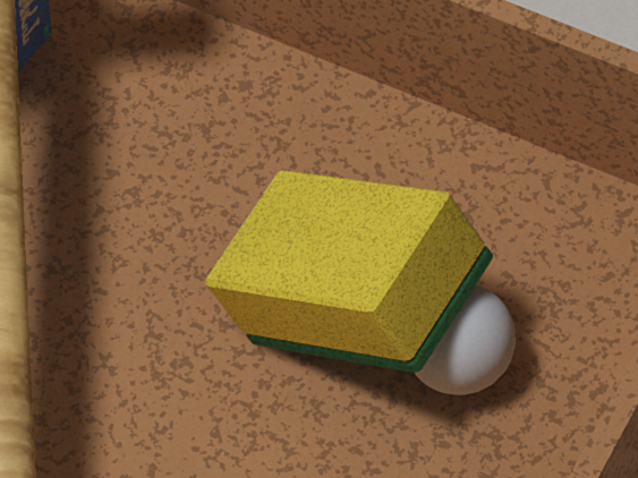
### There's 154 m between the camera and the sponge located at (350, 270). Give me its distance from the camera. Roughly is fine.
It looks closer to 154cm, so I'd double-check that 154 m.

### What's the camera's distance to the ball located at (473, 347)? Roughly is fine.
156cm

